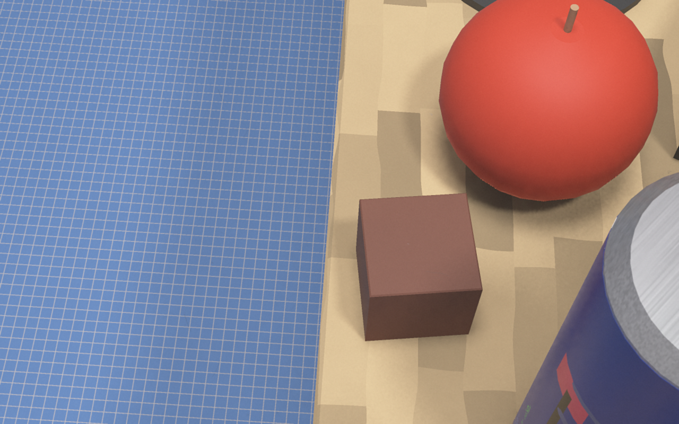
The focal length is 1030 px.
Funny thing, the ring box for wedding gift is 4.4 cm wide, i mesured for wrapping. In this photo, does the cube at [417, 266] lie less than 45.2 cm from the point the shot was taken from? Yes.
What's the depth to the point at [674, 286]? Estimated at 19.2 cm.
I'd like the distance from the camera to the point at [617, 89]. 30.9 cm.
